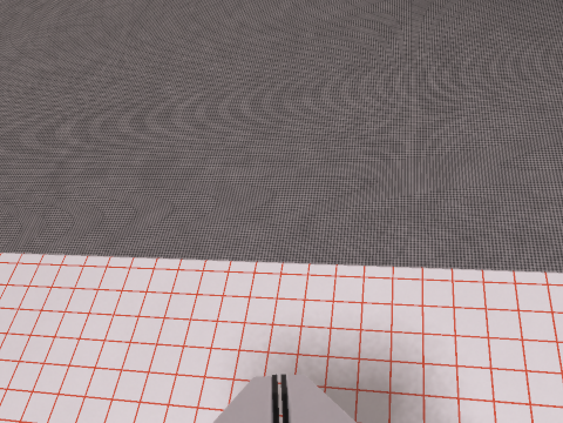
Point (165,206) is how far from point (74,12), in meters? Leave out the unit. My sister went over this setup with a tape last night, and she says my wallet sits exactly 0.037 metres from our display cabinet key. 1.242
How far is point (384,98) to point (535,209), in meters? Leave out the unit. 0.573
